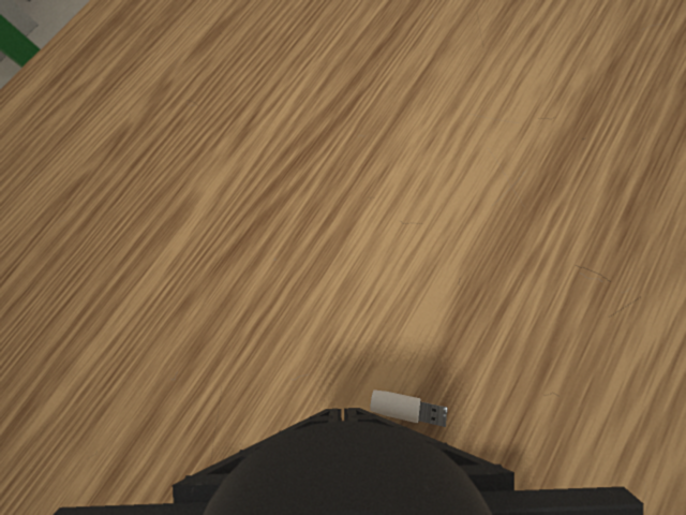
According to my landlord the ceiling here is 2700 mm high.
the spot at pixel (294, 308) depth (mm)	192
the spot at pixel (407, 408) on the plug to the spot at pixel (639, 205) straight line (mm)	155
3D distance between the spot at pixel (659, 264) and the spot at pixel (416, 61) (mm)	191
